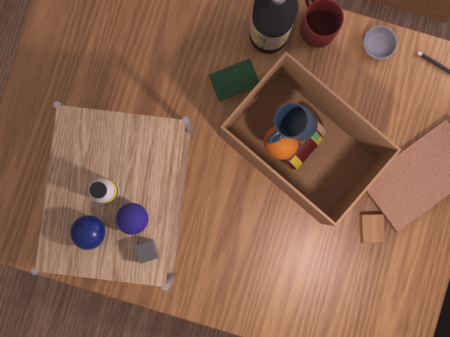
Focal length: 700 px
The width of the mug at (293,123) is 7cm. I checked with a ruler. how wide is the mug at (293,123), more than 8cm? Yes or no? No.
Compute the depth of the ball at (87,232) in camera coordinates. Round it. 105cm.
